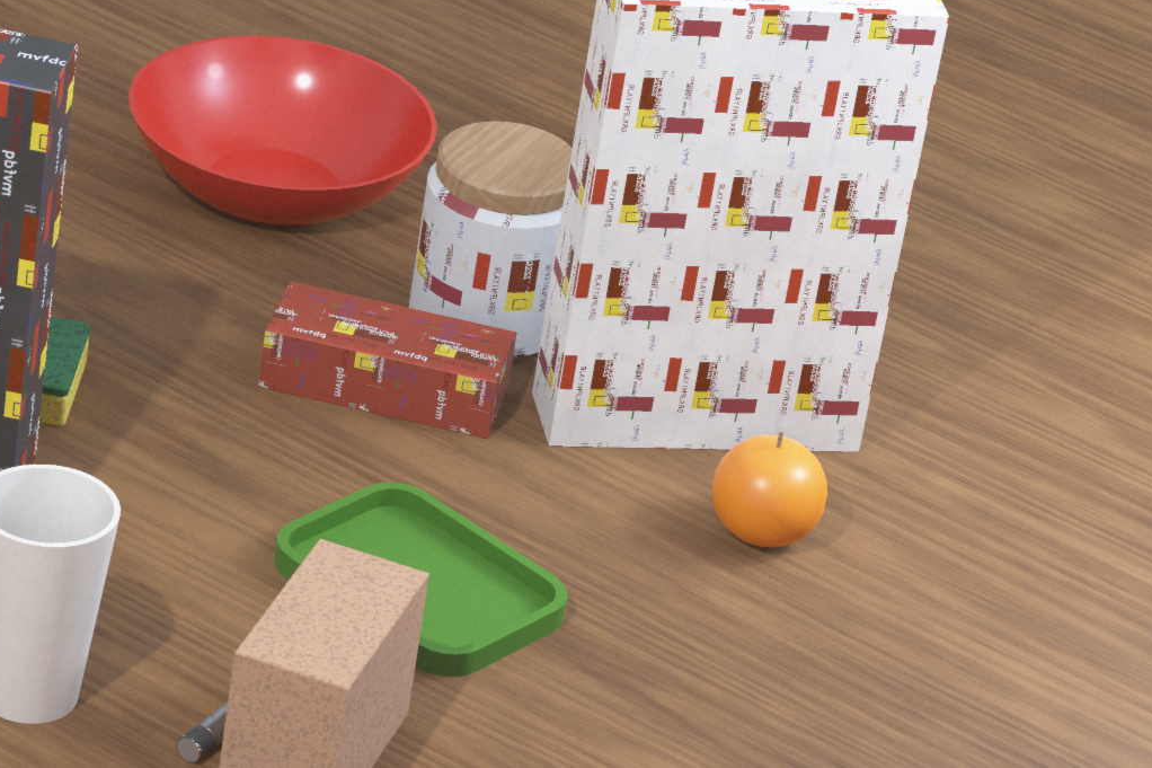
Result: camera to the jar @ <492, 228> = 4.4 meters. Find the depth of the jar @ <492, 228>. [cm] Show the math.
Distance from the camera = 440.0 cm (given)
Answer: 440.0 cm
